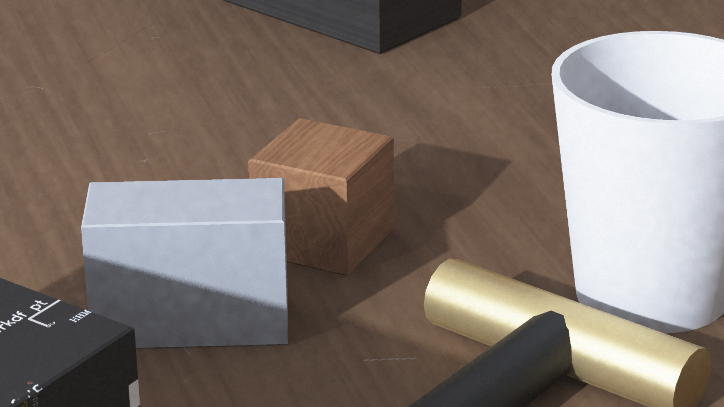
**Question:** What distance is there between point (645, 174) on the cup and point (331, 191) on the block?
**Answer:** They're about 0.134 m apart.

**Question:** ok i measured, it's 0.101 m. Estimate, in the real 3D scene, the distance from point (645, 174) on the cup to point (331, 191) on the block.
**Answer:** From what you told me, 0.101 m.

